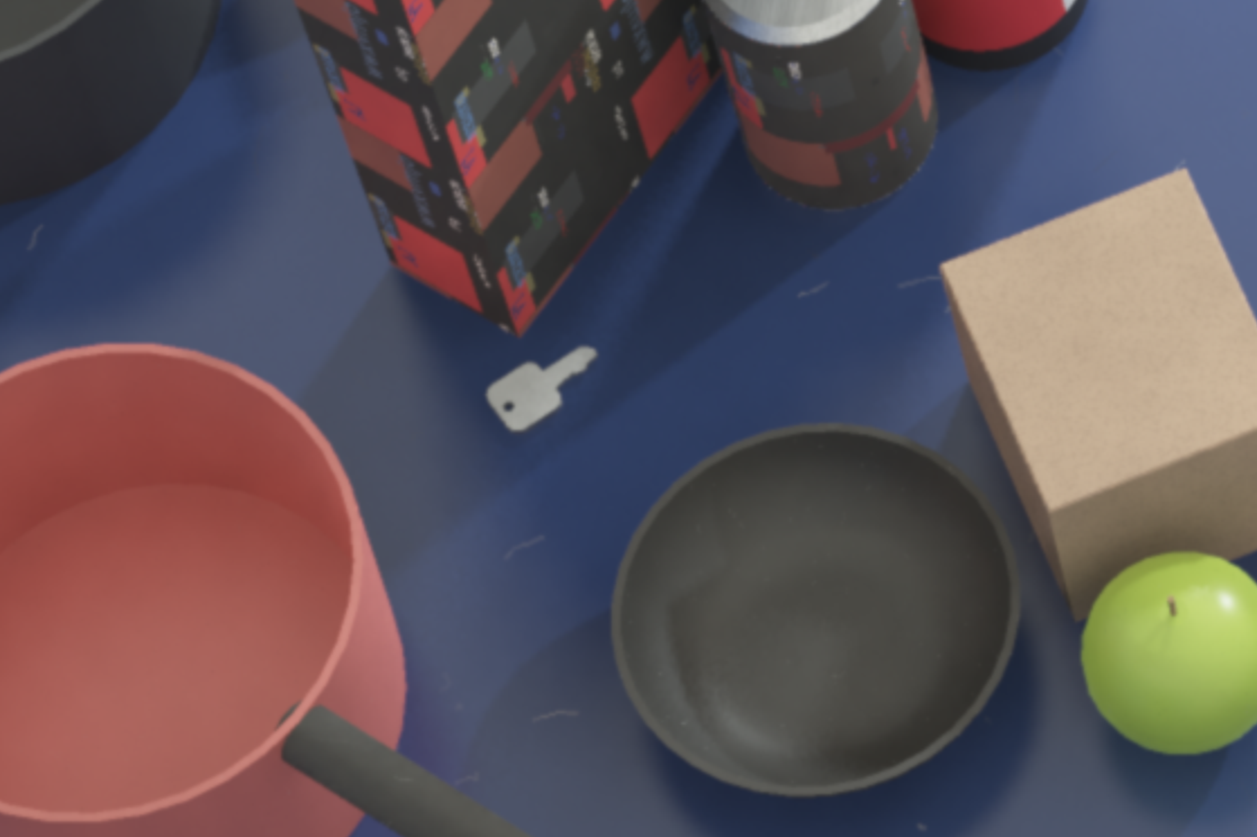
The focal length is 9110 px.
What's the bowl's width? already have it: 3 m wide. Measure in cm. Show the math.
3 m can't be right, so I'll go by the picture.
Depth ~ 295.5 cm
Endpoints: (676, 749), (957, 468)
Span in the image = sqrt((957 - 676)**2 + (749 - 468)**2) = 397 px
Physical span = depth * span in the image / focal length = 295.5 * 397 / 9110 = 12.9 cm
